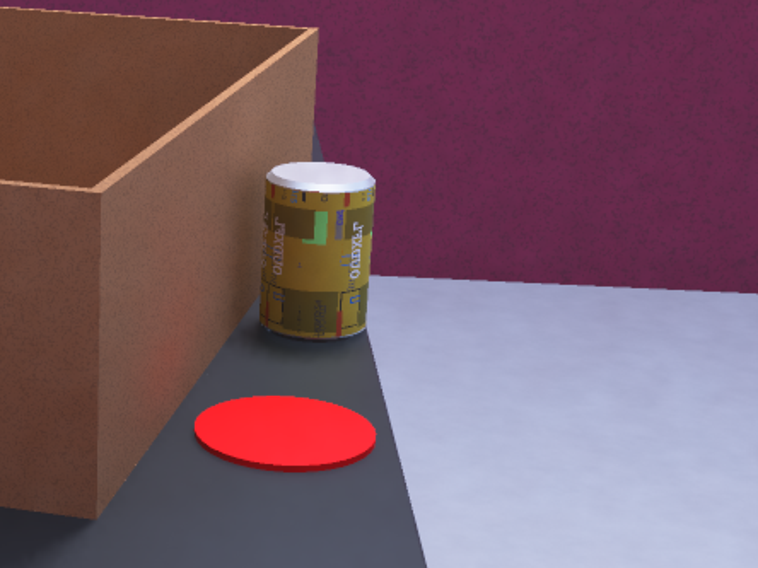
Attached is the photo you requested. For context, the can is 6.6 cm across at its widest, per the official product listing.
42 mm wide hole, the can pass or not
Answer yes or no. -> no
